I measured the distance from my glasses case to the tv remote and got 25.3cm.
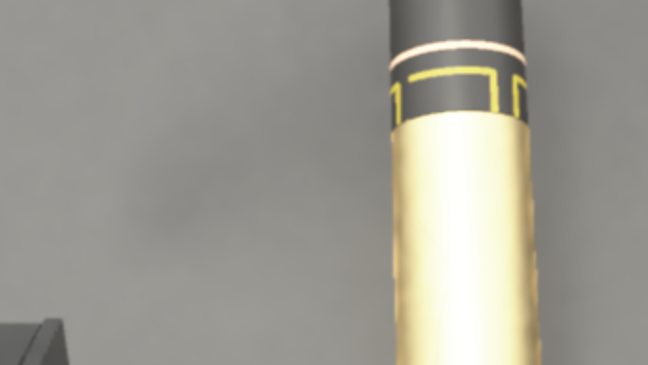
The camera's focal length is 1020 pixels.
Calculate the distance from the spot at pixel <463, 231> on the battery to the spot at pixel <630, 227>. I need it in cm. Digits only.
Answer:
2.2
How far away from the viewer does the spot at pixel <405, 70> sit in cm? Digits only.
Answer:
10.5
